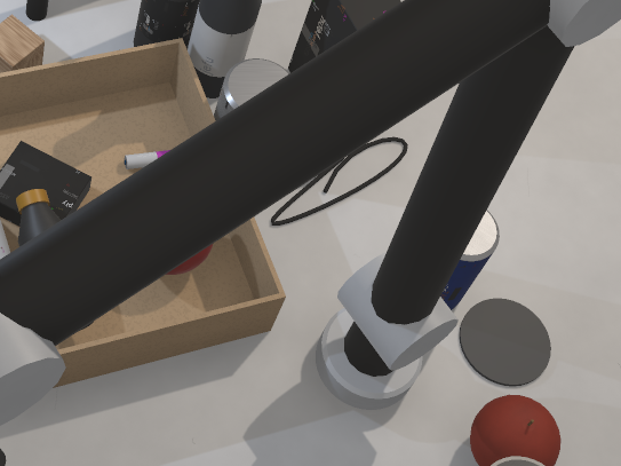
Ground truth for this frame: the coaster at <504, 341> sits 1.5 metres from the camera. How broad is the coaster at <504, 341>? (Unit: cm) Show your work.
Depth ≈ 150.0 cm (as stated)
Opposite edges: (468, 313), (541, 371)
Apparent size = √((541 - 468)² + (371 - 313)²) = 93 px
Focal length ≈ 1490 px
Real size = depth × apparent size / focal length = 150.0 × 93 / 1490 = 9.4 cm
